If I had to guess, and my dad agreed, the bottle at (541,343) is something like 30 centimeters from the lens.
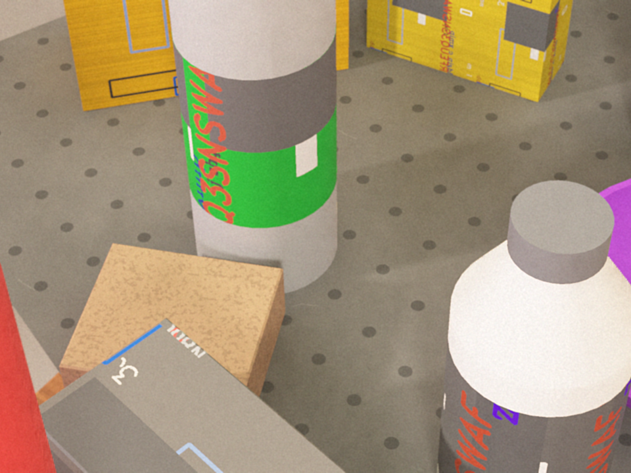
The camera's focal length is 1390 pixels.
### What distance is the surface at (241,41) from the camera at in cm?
47.6 centimeters

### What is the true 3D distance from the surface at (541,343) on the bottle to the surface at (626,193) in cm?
17.2 centimeters

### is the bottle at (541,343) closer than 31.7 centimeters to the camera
no

